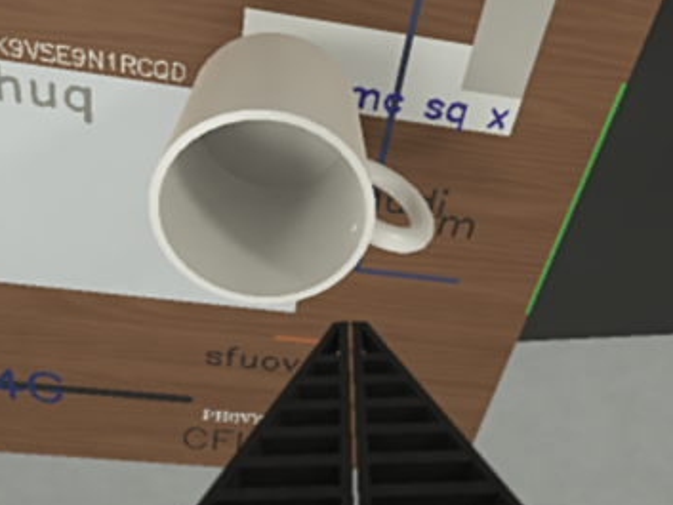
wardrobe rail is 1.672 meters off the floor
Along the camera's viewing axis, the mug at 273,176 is 0.319 meters out.
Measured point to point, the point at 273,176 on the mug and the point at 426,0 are 0.111 meters apart.
